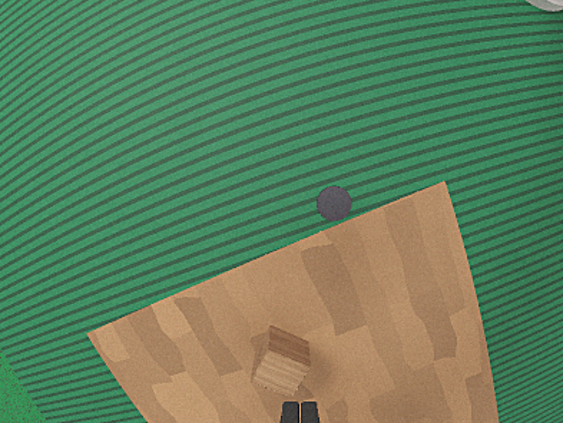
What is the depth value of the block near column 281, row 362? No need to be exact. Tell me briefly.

Looks like 24cm.

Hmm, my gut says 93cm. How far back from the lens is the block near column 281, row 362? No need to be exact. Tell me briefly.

It's 24cm away.

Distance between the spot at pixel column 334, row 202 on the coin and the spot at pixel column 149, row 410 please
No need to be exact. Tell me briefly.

Somewhere around 25cm.

